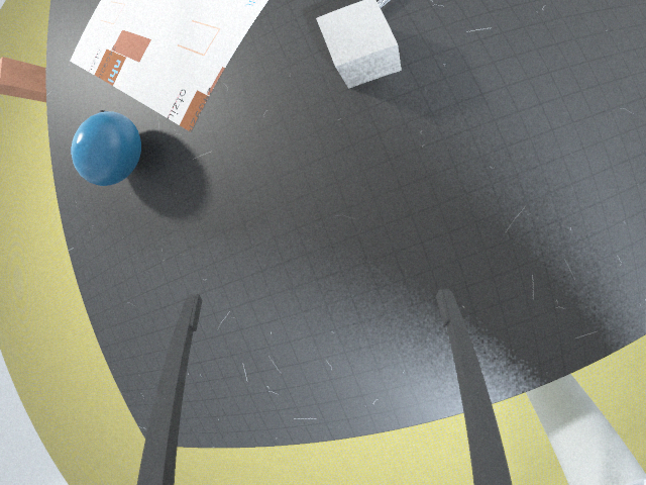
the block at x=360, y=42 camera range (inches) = 7
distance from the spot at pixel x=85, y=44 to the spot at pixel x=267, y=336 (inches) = 18
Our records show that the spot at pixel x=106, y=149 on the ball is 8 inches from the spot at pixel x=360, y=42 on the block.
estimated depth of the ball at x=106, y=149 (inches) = 8
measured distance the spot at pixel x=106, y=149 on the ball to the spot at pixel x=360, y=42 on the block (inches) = 8
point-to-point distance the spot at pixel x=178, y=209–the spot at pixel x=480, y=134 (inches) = 9
